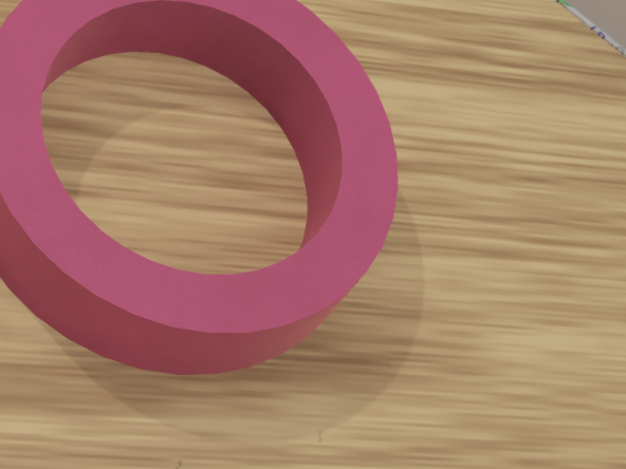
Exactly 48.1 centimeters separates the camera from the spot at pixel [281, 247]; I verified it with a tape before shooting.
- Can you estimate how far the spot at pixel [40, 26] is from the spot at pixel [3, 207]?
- I get 5 centimeters.
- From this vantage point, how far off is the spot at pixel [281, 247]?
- 48.1 centimeters, going by the figure you gave.
